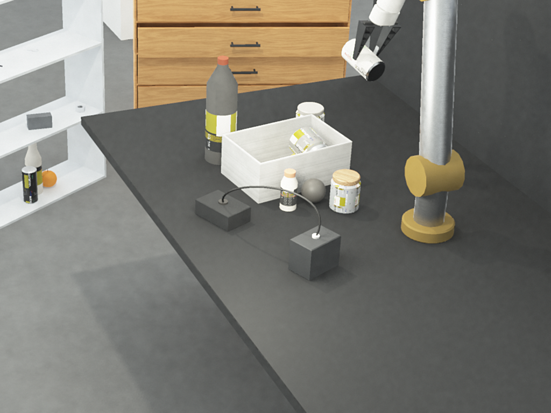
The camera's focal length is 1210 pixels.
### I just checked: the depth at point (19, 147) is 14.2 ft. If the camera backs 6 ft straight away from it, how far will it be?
20.2 ft

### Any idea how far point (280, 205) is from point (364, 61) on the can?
1.5 ft

